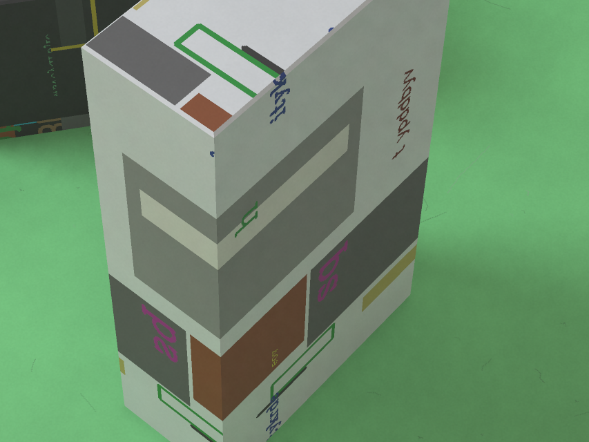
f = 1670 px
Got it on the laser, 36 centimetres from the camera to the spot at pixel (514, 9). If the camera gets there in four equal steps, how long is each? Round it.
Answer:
9 centimetres
